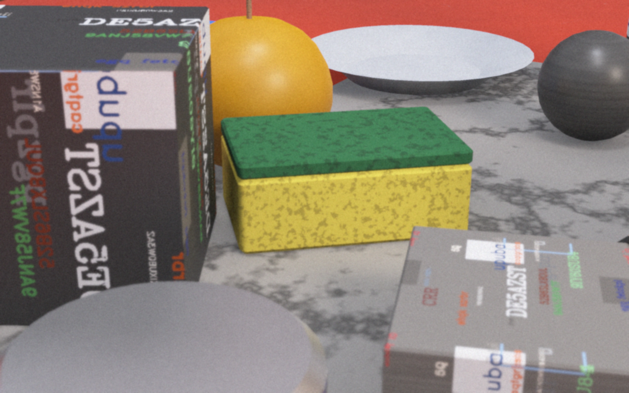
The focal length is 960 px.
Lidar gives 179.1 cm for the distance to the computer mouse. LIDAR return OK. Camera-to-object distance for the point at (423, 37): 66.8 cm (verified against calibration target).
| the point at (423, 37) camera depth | 66.8 cm |
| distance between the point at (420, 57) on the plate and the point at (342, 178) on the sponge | 29.7 cm |
